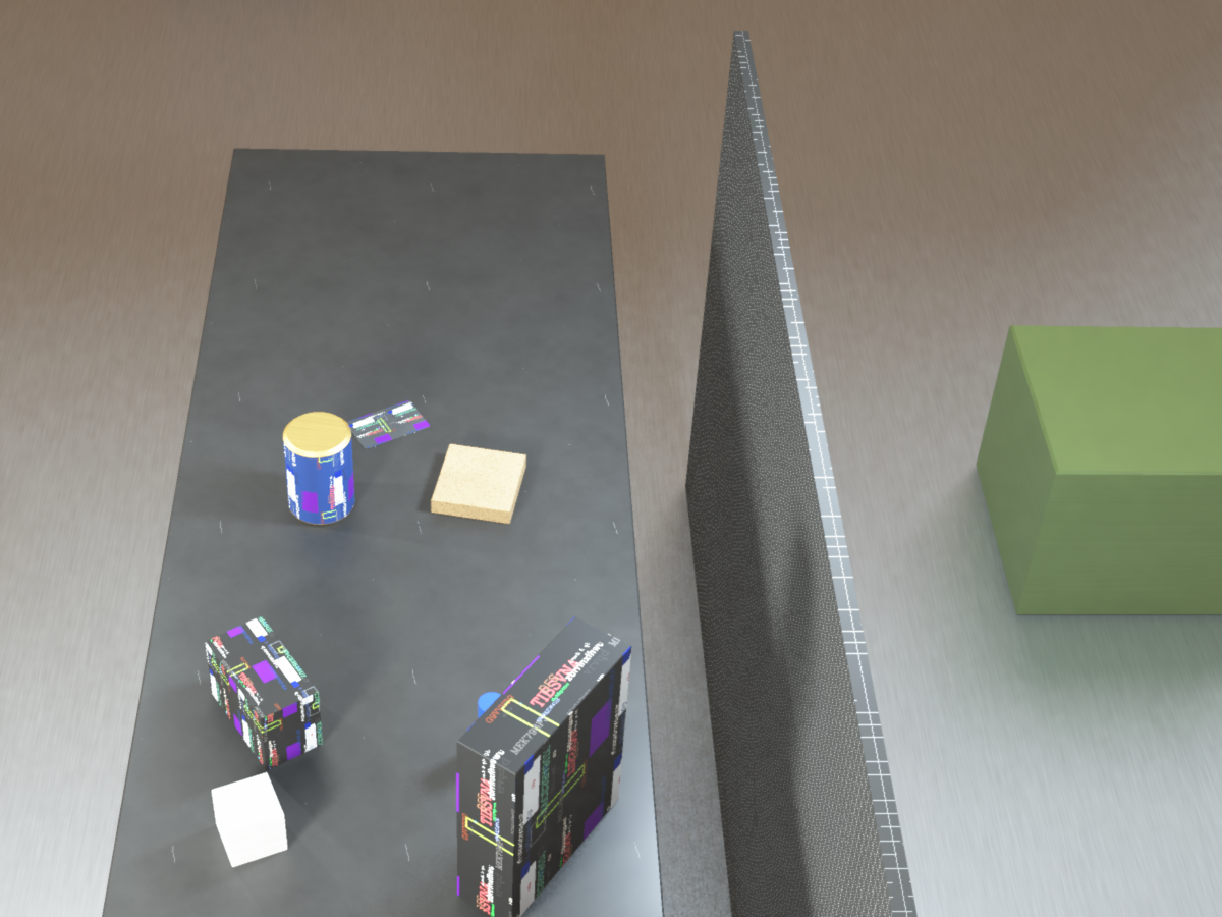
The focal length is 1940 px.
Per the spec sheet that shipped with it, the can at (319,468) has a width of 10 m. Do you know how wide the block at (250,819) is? 0.06 m
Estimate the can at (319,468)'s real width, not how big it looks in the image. About 0.07 m, going by the photo. Is 10 m a typo?
